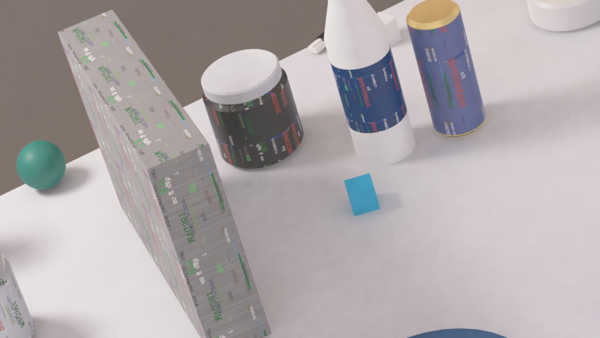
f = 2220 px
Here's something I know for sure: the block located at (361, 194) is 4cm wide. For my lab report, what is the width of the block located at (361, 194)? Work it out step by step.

Real size ≈ 4.0 cm, as given
Answer: 4.0 cm
